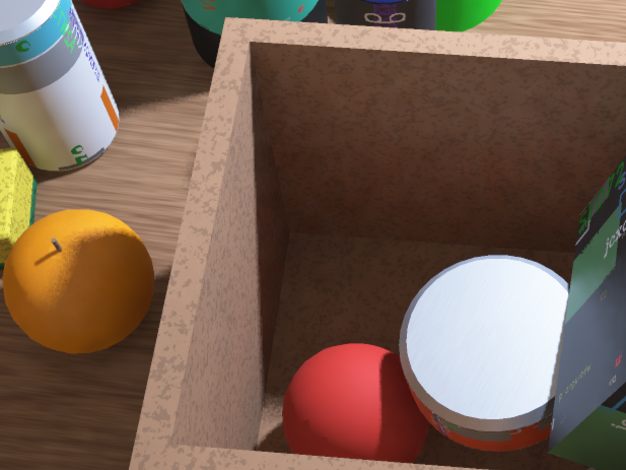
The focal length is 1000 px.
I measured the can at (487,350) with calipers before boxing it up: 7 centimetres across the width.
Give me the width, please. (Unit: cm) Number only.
7
